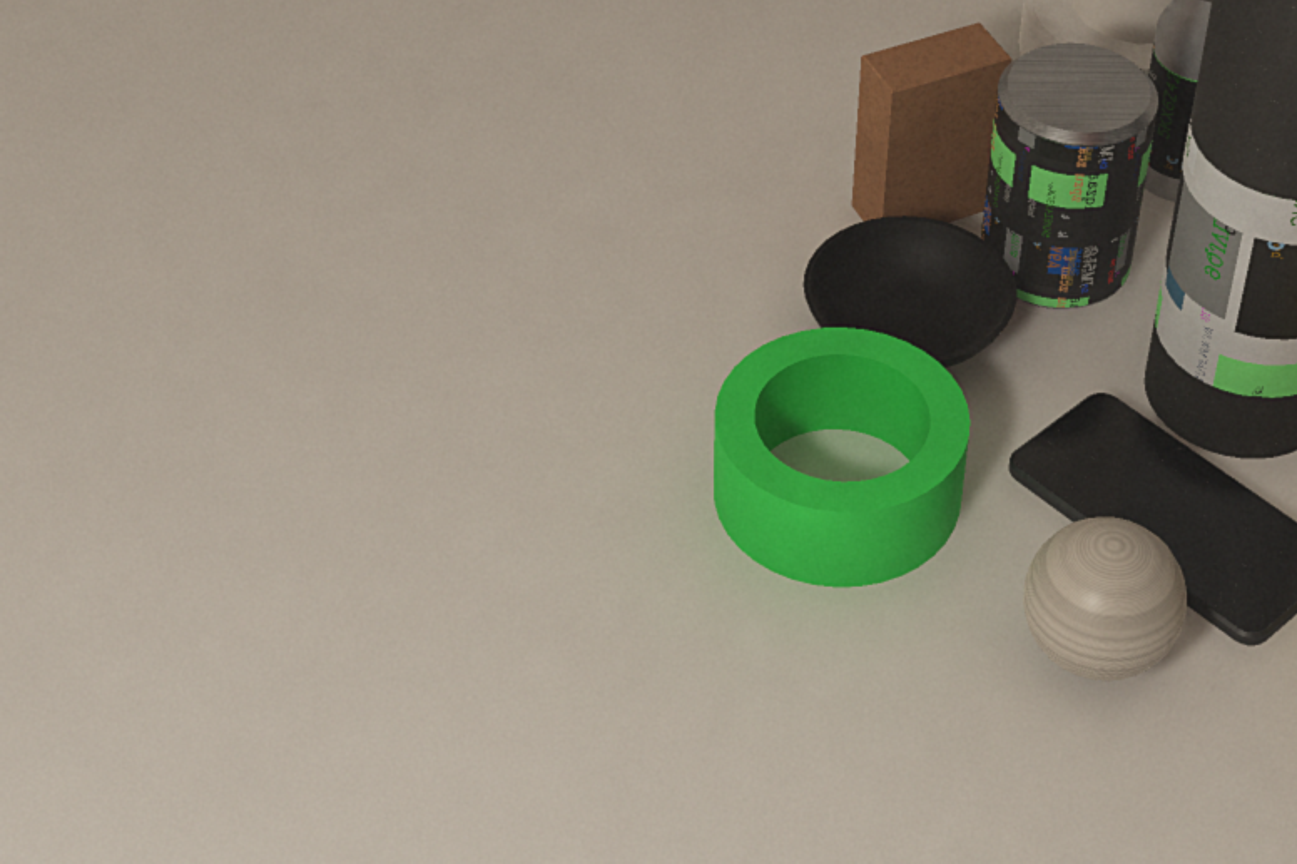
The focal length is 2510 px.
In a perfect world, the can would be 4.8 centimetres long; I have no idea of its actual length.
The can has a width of 7.1 centimetres.
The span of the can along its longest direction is 12.6 centimetres.
